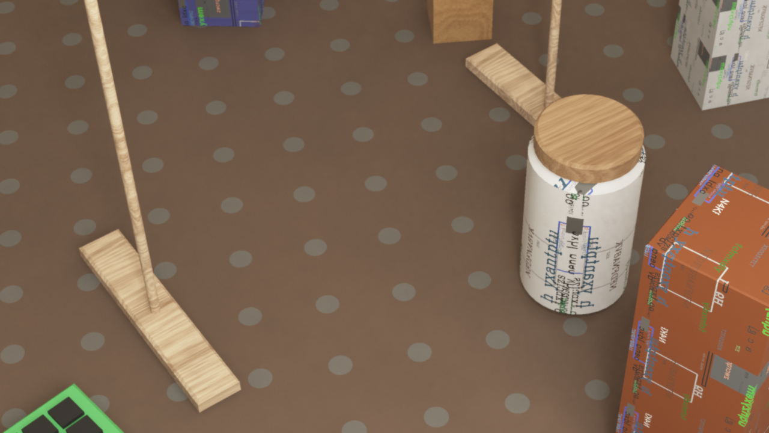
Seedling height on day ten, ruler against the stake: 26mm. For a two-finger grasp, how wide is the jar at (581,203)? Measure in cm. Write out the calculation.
Depth ≈ 91.3 cm
Edge pixels: (525, 195), (637, 212)
Size in pixels = √((637 - 525)² + (212 - 195)²) = 113 px
Focal length ≈ 1480 px
Real size = depth · size in pixels / focal length = 91.3 · 113 / 1480 = 7.0 cm
